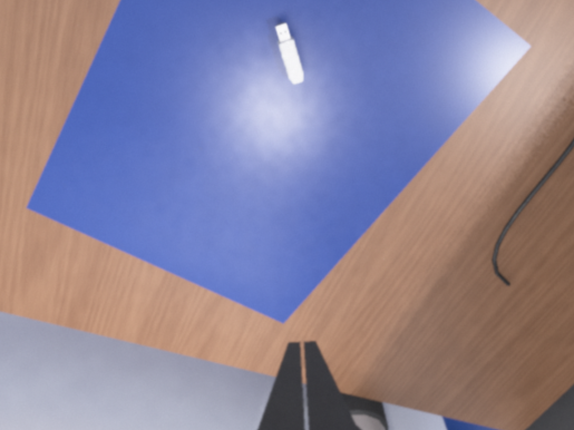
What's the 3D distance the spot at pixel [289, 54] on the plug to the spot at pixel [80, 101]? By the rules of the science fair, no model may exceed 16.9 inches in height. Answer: The segment joining the spot at pixel [289, 54] on the plug and the spot at pixel [80, 101] has a length of 6.9 inches.
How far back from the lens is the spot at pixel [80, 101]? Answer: Seen from the camera, the spot at pixel [80, 101] lies at a depth of 15.7 inches.
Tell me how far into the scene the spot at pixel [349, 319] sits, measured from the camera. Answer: The camera is separated from the spot at pixel [349, 319] by 21.5 inches.
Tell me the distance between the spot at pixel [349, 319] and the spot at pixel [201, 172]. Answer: A straight line from the spot at pixel [349, 319] to the spot at pixel [201, 172] would be 9.4 inches long.
